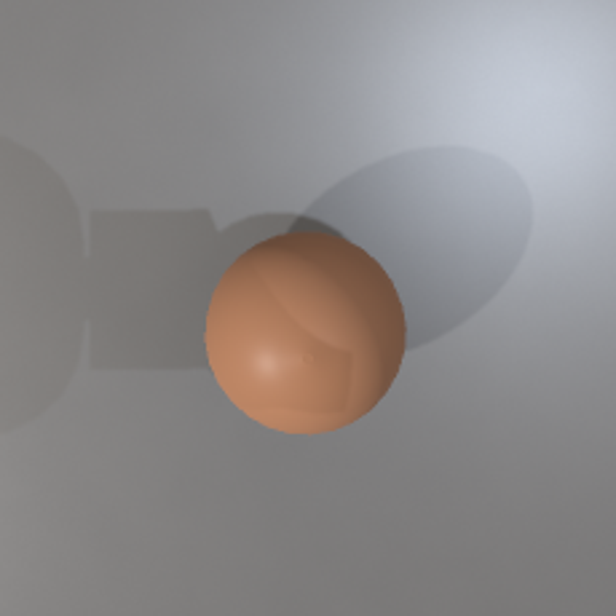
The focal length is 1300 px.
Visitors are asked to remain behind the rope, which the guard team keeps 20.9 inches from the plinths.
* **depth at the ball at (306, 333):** 9.5 inches
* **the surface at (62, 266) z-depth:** 10.9 inches
